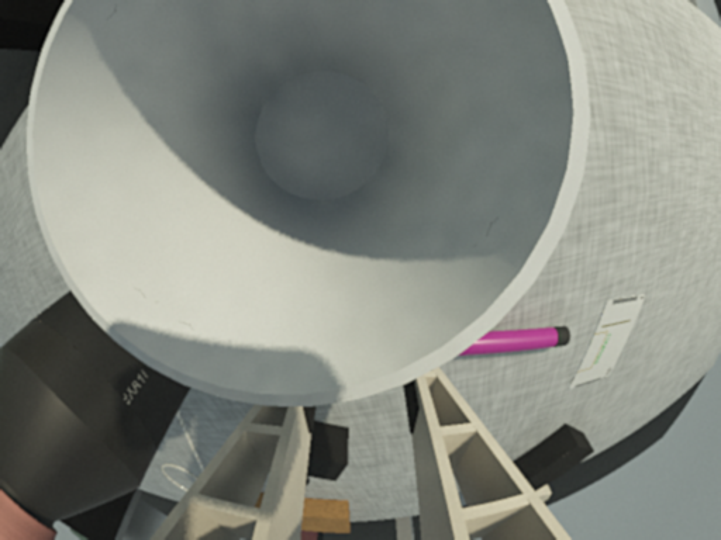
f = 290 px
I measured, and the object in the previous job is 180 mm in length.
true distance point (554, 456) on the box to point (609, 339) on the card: 130 mm.
